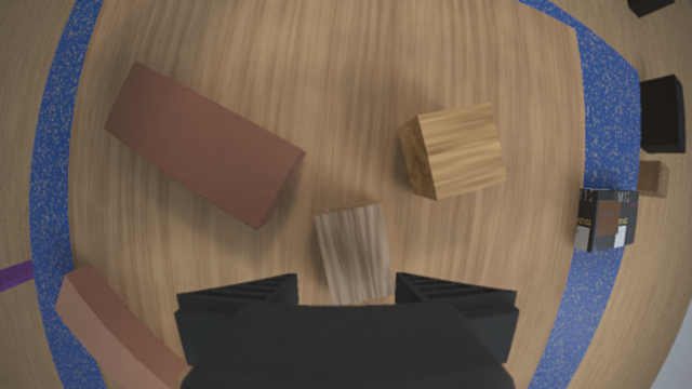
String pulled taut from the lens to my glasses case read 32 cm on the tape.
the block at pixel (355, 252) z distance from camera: 14.8 cm
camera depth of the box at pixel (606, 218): 15.8 cm
